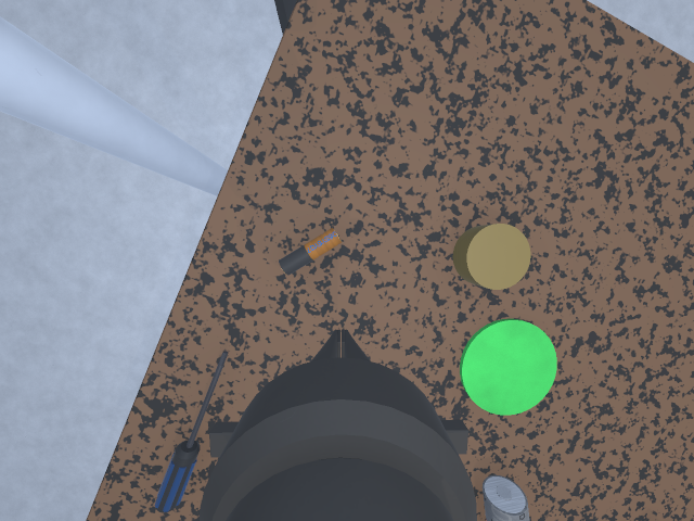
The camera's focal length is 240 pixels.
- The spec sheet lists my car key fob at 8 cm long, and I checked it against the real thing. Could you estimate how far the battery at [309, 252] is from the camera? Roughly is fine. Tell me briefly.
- The camera sees the battery at [309, 252] at a depth of 18 cm.
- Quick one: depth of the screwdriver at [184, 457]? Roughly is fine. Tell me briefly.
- The screwdriver at [184, 457] sits 19 cm from the camera.
